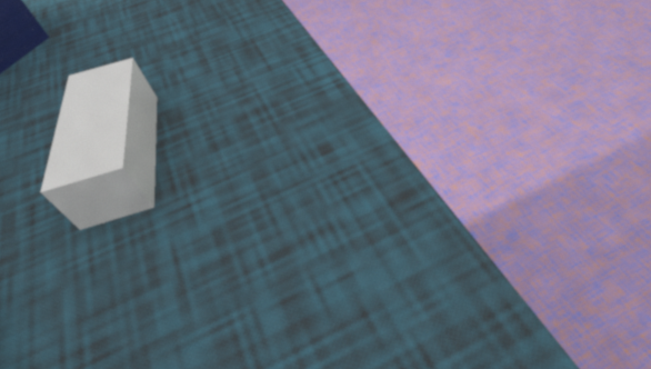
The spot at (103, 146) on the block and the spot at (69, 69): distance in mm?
157

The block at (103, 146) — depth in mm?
246

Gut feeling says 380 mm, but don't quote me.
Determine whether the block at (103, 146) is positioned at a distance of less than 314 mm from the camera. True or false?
True

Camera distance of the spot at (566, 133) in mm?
1213

